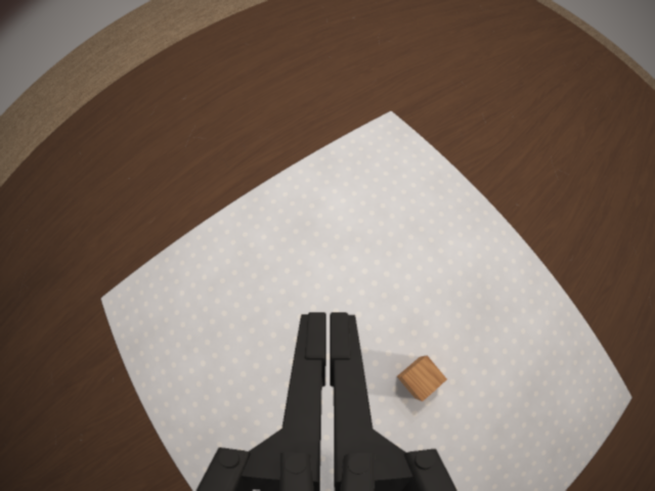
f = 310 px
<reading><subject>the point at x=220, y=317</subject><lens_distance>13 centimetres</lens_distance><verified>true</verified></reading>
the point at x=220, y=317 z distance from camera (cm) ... 13
